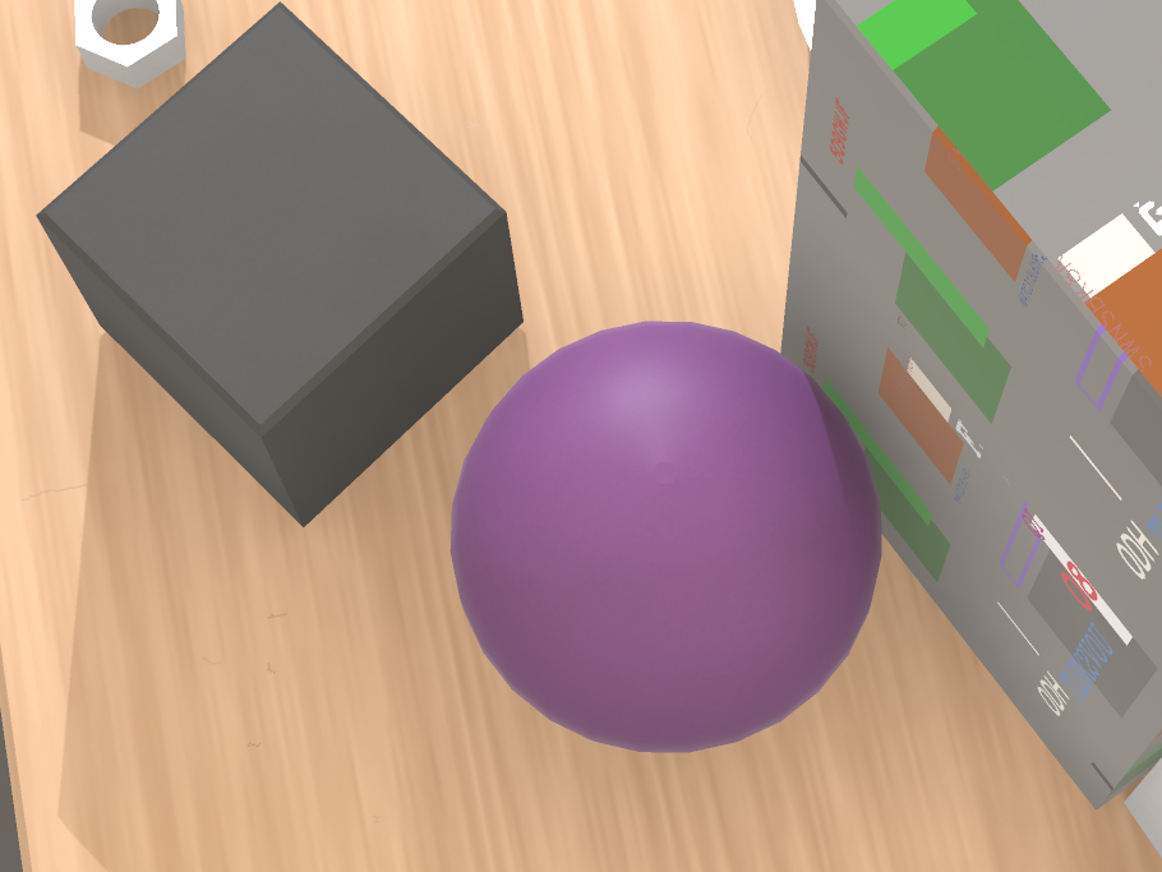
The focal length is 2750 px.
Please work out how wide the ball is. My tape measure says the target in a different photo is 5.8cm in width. 7cm
